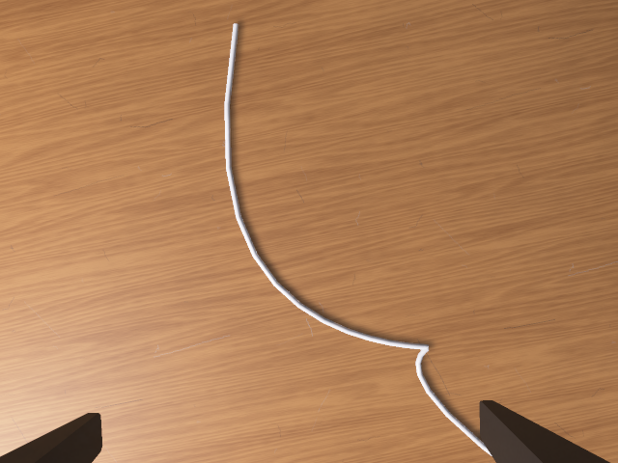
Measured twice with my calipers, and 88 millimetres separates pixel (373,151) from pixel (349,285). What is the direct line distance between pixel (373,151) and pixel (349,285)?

It's 88 millimetres.

